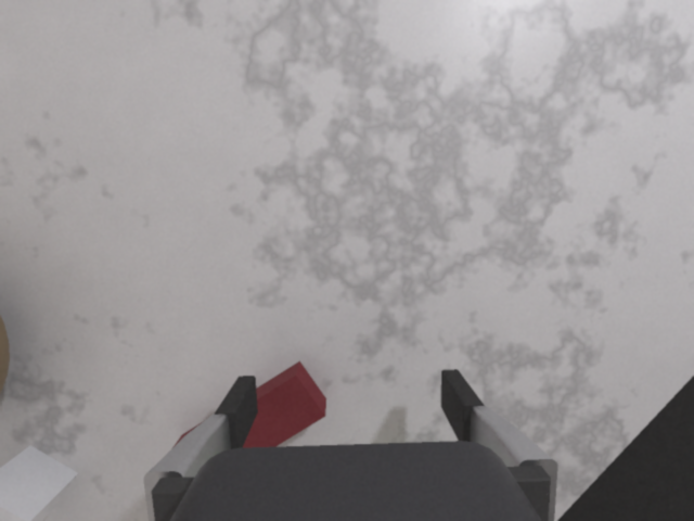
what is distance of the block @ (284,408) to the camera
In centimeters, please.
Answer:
18.5
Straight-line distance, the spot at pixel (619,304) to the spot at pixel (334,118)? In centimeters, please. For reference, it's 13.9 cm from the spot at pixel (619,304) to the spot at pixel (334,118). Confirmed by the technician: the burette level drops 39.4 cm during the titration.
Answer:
13.9
